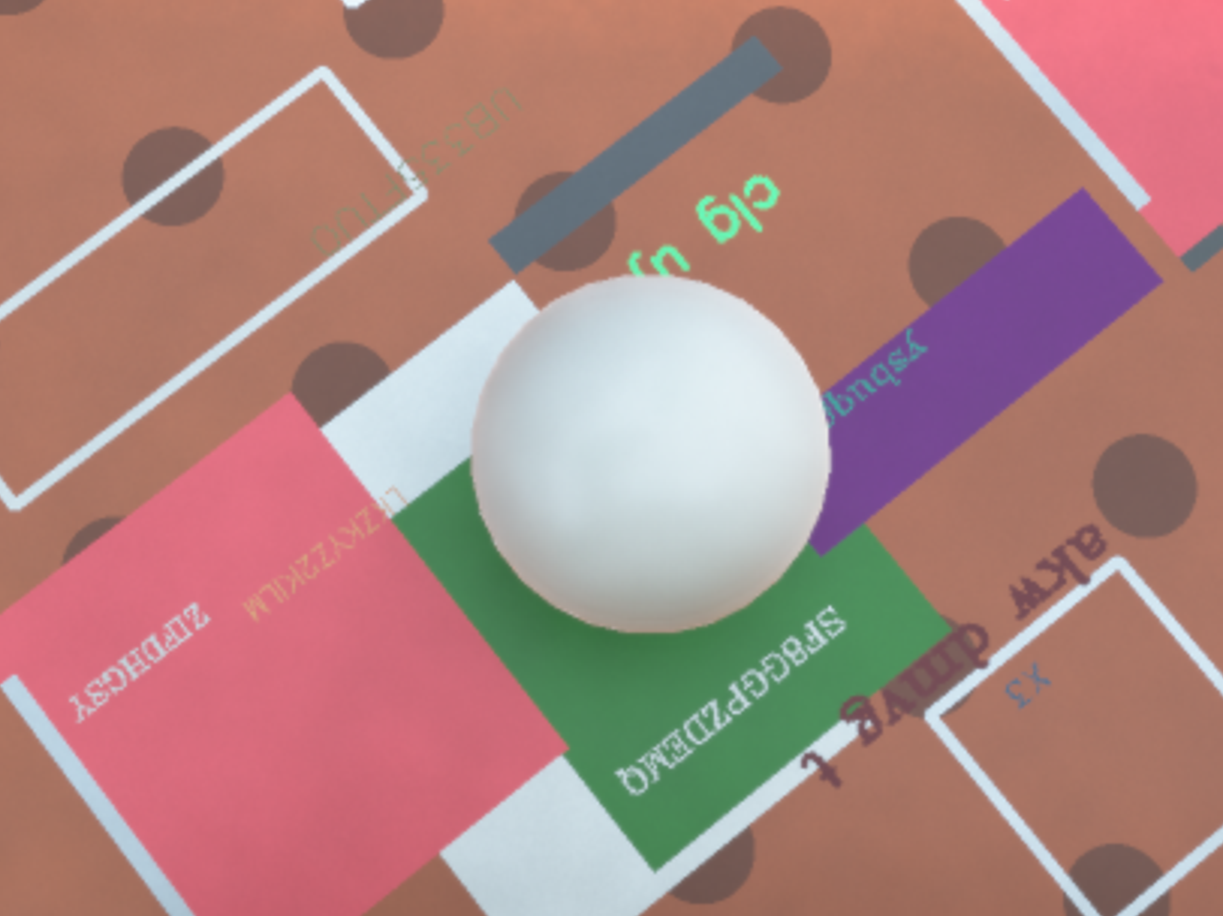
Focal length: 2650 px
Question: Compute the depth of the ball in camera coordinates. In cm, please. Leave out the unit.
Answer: 39.2

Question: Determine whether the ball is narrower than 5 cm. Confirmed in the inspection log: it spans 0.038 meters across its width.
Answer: yes

